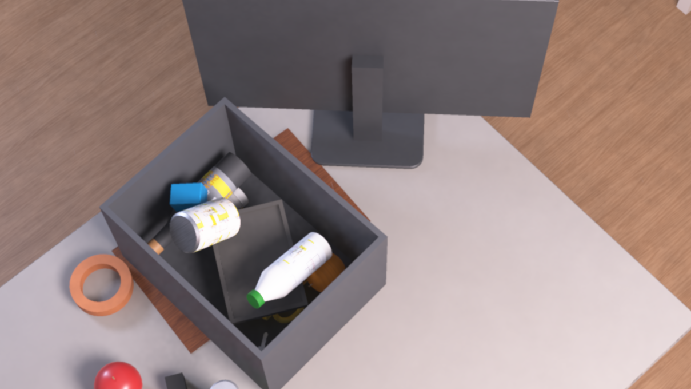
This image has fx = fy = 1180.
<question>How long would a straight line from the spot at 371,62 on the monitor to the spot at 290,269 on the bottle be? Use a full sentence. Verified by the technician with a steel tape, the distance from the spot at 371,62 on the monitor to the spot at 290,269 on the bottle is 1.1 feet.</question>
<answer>The distance from the spot at 371,62 on the monitor to the spot at 290,269 on the bottle is 1.1 feet.</answer>
